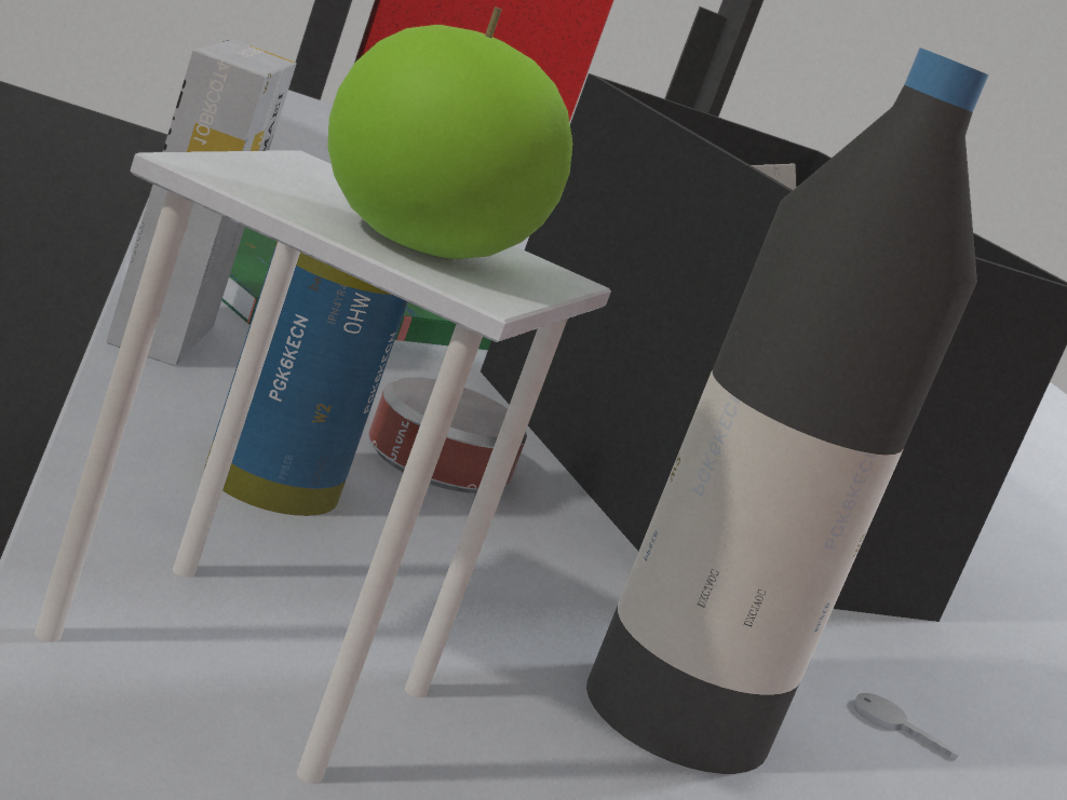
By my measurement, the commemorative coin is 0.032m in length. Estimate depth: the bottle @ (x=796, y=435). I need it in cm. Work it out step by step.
Actual size ≈ 31.2 cm
Edge pixels: (665, 759), (953, 60)
Size in pixels = √((953 − 665)² + (759 − 60)²) = 756 px
Focal length ≈ 1520 px
Depth = focal length × actual size / size in pixels = 1520 × 31.2 / 756 = 62.7 cm
